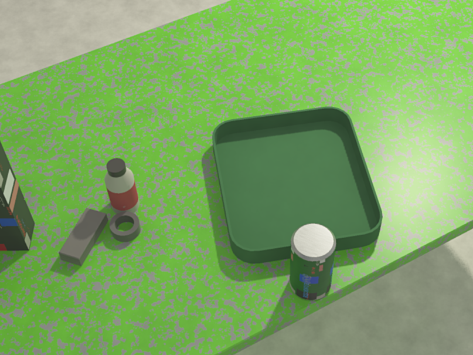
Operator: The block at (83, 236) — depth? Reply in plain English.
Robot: About 1256 millimeters from the camera.
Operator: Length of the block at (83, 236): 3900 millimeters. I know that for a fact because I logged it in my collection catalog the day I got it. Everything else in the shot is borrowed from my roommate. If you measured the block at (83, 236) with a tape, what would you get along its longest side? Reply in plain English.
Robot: It looks closer to 97 millimeters, so I'd double-check that 3900 millimeters.
